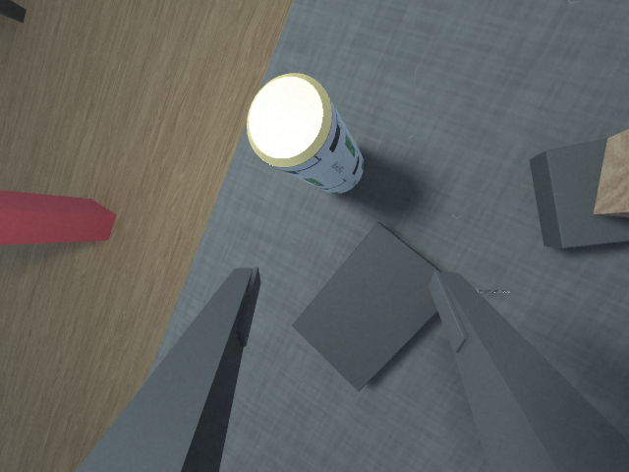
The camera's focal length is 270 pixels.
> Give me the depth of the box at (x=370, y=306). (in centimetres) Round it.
About 25 cm.
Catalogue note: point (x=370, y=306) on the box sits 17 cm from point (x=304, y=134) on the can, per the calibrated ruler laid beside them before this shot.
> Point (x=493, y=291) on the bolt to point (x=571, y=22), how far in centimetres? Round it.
About 23 cm.
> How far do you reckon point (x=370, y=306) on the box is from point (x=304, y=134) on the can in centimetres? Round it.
17 cm.
